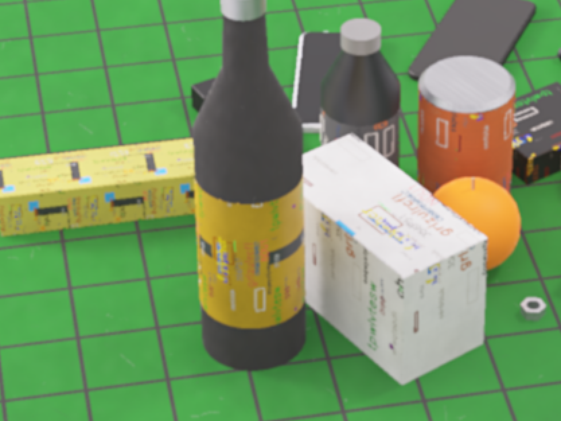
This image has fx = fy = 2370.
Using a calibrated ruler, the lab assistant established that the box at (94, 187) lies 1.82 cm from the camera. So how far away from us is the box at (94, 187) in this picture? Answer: About 1.82 m, going by the photo. Is 1.82 cm a typo?
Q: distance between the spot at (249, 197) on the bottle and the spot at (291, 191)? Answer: ~0.03 m
